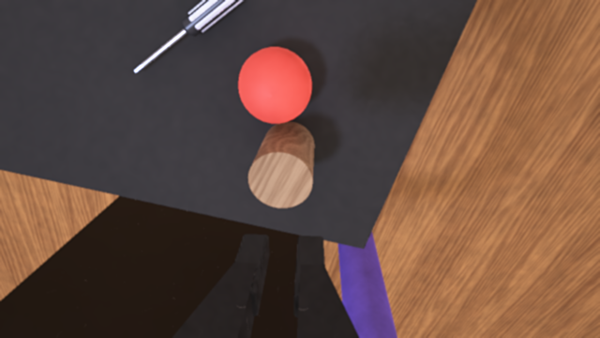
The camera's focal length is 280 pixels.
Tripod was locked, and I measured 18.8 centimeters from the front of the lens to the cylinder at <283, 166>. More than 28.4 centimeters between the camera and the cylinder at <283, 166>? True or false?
false
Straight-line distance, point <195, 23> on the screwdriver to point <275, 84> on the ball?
7.8 centimeters
